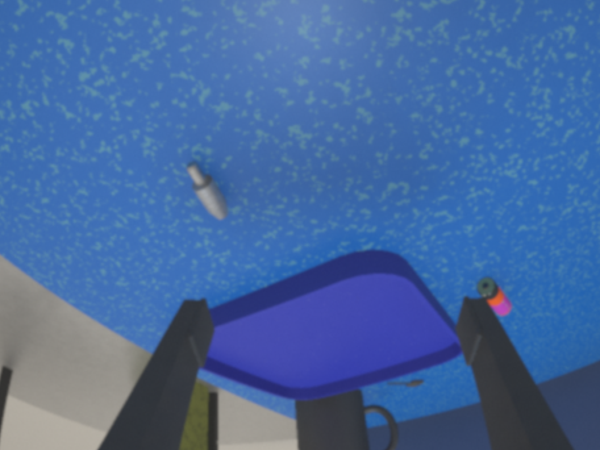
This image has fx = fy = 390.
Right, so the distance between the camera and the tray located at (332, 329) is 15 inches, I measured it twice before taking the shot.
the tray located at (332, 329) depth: 15 inches
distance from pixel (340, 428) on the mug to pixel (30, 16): 23 inches
